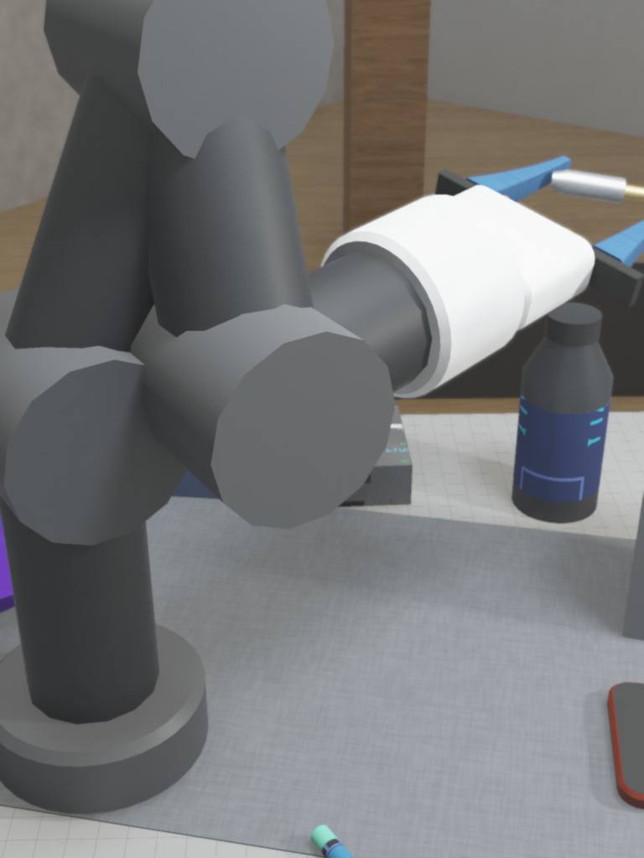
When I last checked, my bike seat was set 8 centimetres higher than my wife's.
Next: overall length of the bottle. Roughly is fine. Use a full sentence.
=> The longest visible dimension of the bottle is 13 centimetres.
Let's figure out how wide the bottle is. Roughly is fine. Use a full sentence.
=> The width across the bottle works out to 5 centimetres.
